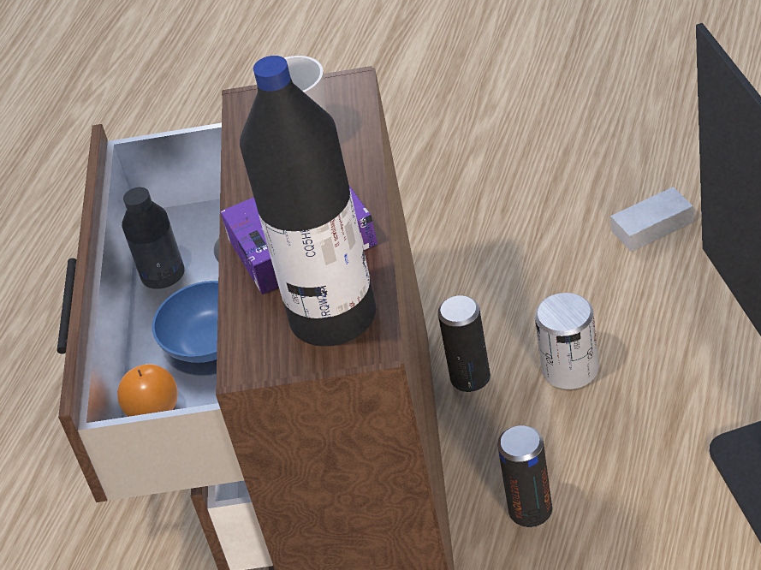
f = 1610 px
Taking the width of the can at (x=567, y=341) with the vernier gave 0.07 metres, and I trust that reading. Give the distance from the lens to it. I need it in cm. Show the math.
True size = 7.0 cm, as given
Endpoints: (538, 343), (596, 338)
Apparent size = √((596 − 538)² + (343 − 338)²) = 58 px
Distance from the camera = focal length × true size / apparent size = 1610 × 7.0 / 58 = 194.3 cm
